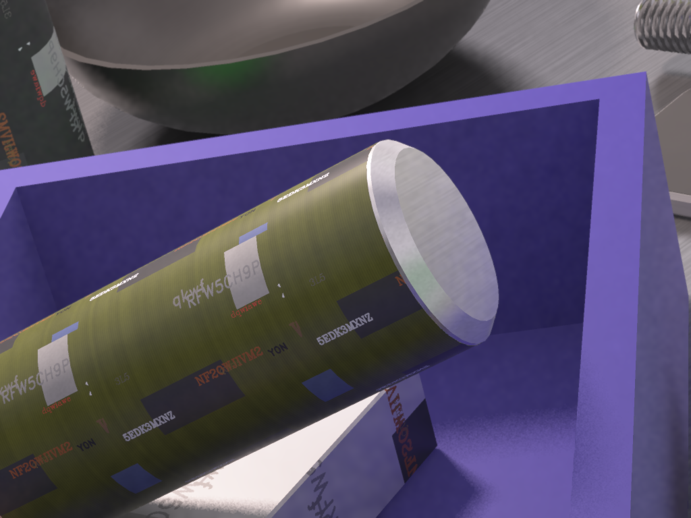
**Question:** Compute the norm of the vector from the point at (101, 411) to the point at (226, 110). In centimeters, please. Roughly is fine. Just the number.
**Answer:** 27

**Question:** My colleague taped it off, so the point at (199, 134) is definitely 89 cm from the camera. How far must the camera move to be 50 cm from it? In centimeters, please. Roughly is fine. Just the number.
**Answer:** 39

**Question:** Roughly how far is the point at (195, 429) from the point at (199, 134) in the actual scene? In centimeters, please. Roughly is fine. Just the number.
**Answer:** 33

